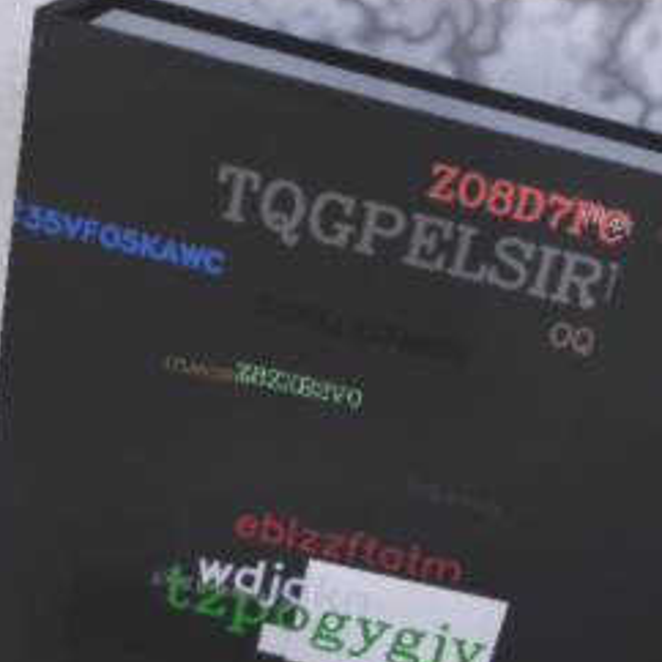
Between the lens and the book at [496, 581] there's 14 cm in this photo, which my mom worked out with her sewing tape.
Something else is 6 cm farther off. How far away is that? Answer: 20 cm
